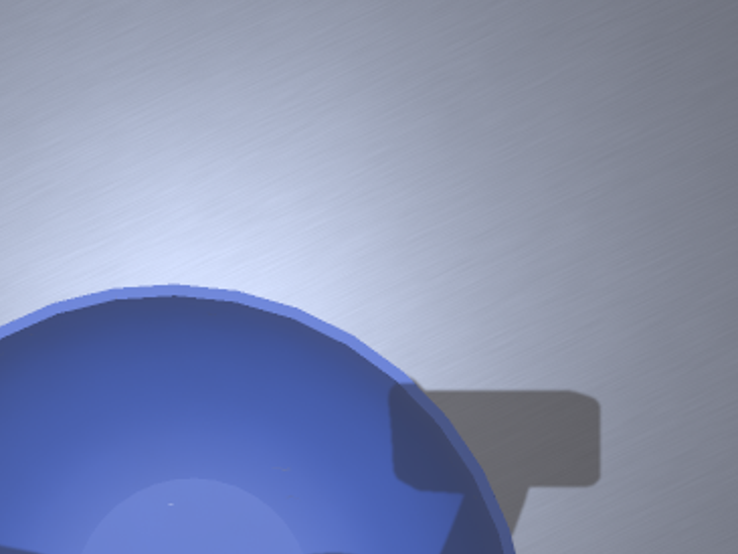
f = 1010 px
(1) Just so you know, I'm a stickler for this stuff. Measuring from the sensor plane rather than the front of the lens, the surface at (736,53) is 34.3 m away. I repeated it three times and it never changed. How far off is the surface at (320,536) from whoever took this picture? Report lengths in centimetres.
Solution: roughly 31.2 cm
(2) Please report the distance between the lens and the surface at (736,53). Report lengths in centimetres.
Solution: That 34.3 m doesn't fit this picture. I'd estimate 34.3 cm.
